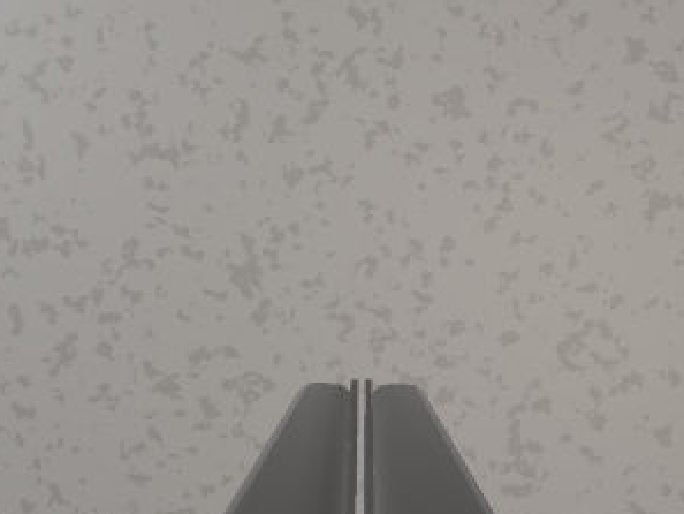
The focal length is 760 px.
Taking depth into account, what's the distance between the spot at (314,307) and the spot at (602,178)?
approx. 5.5 cm
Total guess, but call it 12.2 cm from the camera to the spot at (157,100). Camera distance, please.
approx. 13.1 cm
